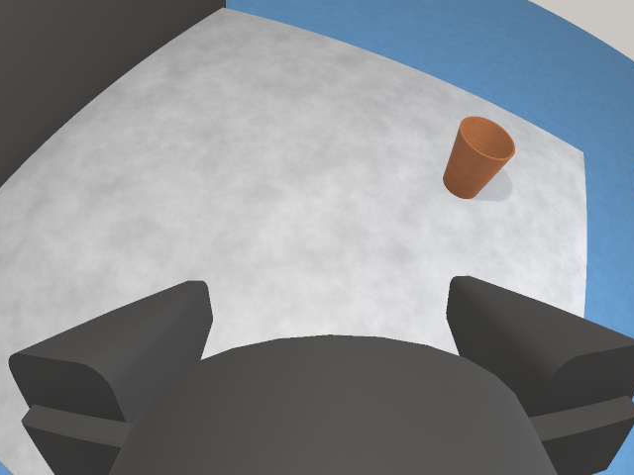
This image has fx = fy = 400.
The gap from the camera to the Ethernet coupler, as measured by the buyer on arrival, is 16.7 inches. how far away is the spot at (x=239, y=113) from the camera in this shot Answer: Approximately 23.5 inches.
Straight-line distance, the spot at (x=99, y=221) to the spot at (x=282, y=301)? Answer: Approximately 10.3 inches.
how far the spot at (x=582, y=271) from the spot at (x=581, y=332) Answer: Approximately 22.7 inches.
